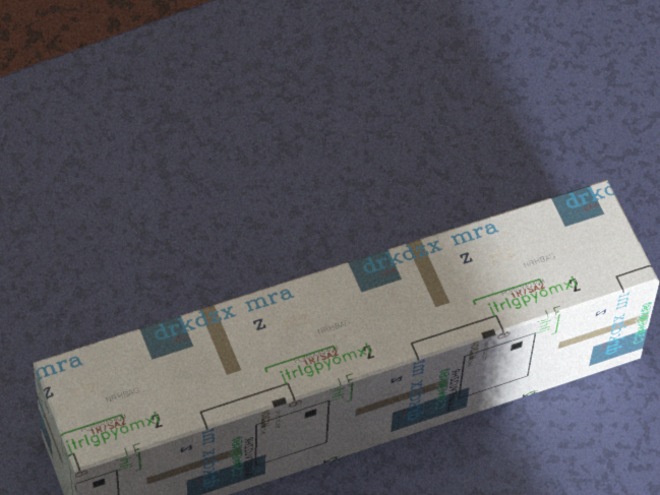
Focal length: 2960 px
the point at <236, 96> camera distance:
37.6 in
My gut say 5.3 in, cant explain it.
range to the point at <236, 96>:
37.6 in
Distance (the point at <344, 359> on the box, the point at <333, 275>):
1.1 in
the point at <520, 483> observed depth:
34.9 in
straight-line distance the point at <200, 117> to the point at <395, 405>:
5.2 in
